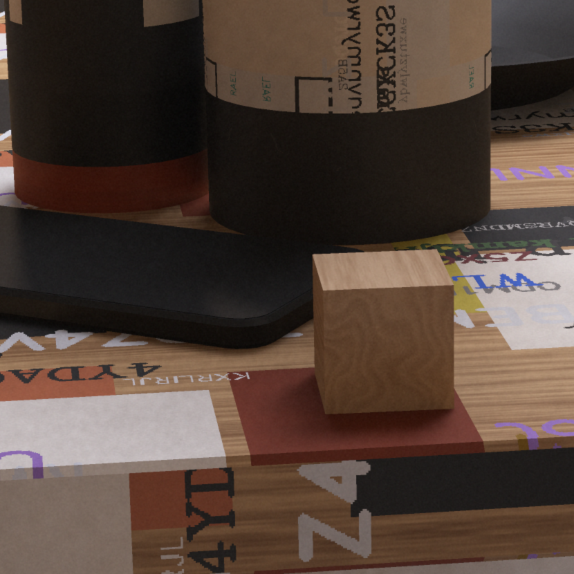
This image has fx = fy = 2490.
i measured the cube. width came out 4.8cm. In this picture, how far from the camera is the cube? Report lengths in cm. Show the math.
True size ≈ 4.8 cm (from the question)
Endpoints: (314, 334), (453, 328)
Apparent size = √((453 − 314)² + (334 − 328)²) = 139 px
Depth = focal length × true size / apparent size = 2490 × 4.8 / 139 = 86.0 cm
